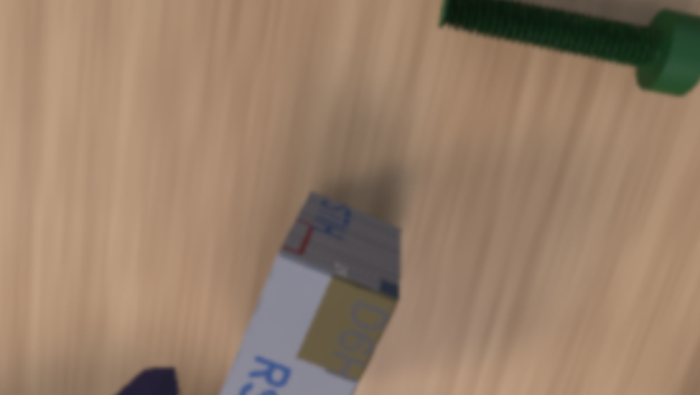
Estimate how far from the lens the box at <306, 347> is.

15.8 cm

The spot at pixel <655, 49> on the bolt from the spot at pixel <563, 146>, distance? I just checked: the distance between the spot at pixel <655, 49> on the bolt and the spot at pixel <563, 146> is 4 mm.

That 4 mm doesn't fit this picture. I'd estimate 4 cm.

